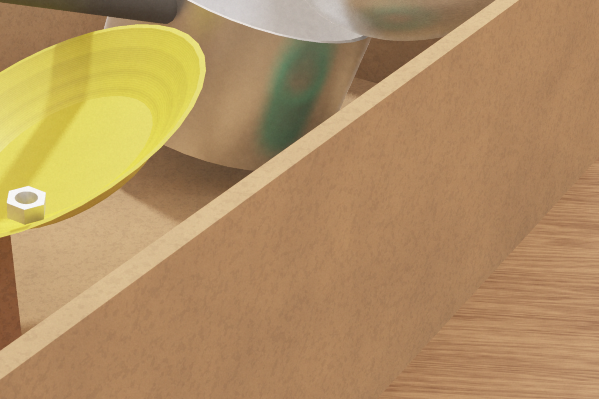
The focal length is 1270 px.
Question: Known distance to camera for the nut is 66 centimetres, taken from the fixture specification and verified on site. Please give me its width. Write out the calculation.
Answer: Depth = 66.0 cm, as given
Endpoints: (7, 205), (45, 205)
Size in pixels = 45 - 7 = 38 px
Physical size = depth * size in pixels / focal length = 66.0 * 38 / 1270 = 2.0 cm
